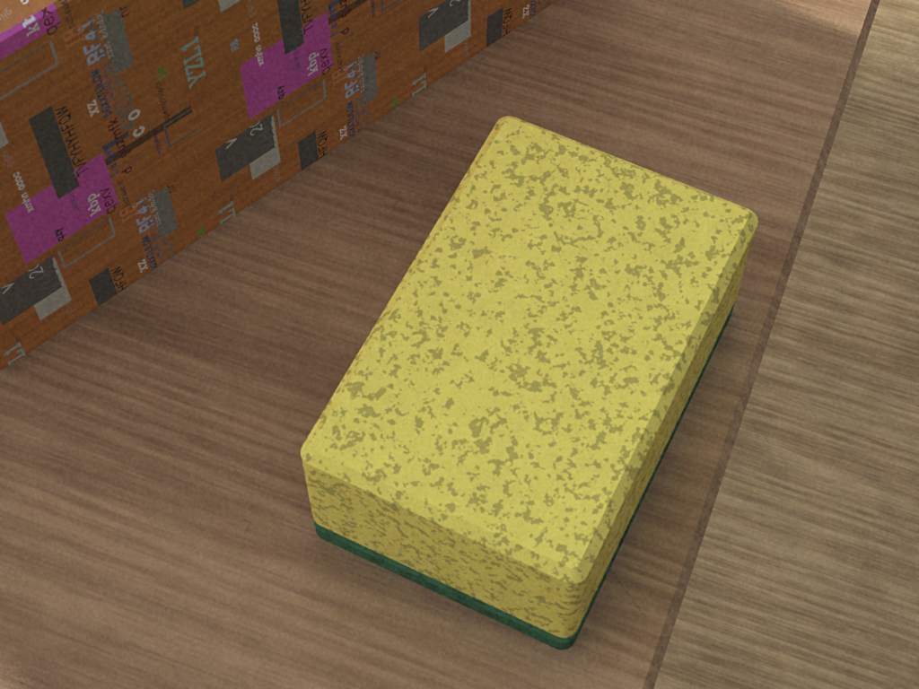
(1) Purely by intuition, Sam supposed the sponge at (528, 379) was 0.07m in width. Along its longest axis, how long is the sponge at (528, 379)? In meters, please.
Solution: 0.09m
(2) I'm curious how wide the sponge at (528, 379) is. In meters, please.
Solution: 0.06m
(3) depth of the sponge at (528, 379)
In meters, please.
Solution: 0.3m
